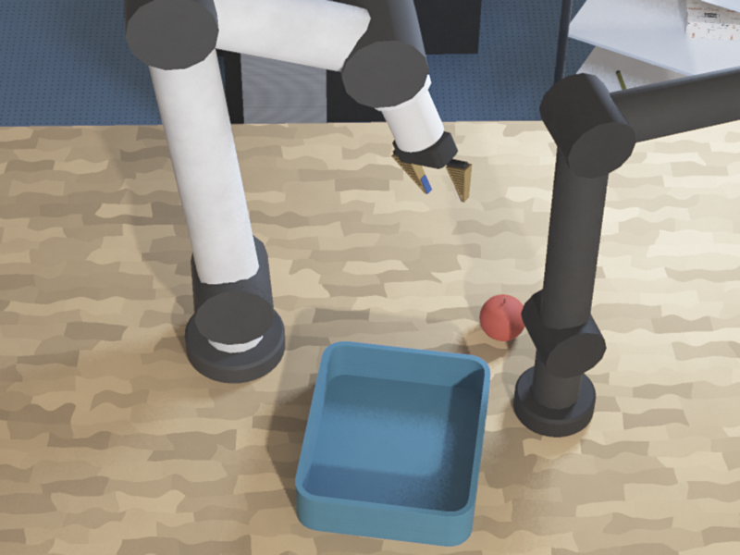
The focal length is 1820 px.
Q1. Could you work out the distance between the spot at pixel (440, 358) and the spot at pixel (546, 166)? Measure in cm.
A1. 48 cm

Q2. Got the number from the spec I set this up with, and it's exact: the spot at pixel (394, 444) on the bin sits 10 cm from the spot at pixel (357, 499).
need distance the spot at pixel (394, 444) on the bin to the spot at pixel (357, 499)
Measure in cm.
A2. Based on your figure, 10 cm.

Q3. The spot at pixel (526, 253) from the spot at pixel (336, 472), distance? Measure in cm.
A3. I get 47 cm.

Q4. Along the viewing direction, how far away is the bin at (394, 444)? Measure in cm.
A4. 232 cm from the camera.

